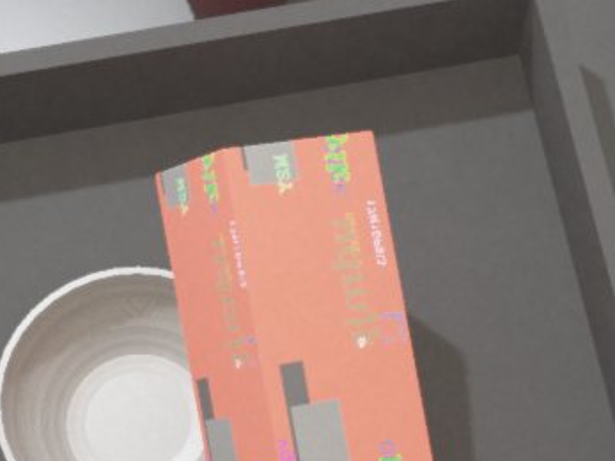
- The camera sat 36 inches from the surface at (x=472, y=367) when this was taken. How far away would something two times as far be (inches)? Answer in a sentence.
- That comes to 72 inches.
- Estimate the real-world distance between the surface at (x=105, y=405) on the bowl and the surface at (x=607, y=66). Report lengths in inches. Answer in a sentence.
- The Euclidean distance from the surface at (x=105, y=405) on the bowl to the surface at (x=607, y=66) measures 10 inches.
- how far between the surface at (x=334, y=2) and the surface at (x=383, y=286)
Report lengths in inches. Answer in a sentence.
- The 3D distance between the surface at (x=334, y=2) and the surface at (x=383, y=286) comes to 6 inches.
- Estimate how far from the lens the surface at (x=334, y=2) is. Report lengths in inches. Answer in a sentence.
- The camera depth at the surface at (x=334, y=2) is 36 inches.
